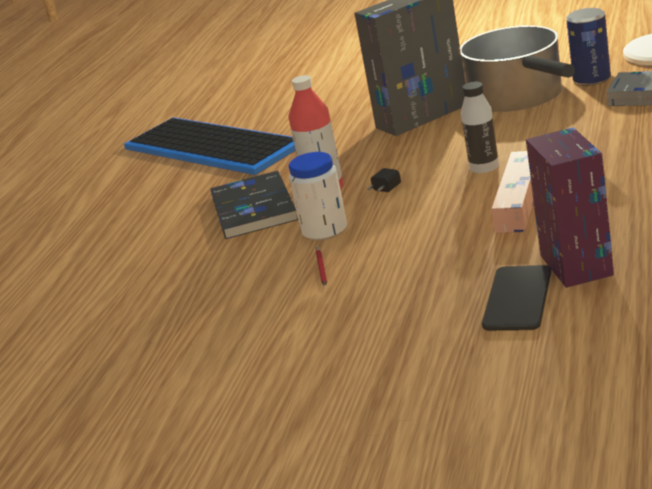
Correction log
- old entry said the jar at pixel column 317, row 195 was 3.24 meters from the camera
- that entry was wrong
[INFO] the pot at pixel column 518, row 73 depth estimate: 2.08 meters.
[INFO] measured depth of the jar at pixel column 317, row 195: 1.77 meters.
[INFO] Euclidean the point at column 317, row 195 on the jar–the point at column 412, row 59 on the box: 0.42 meters.
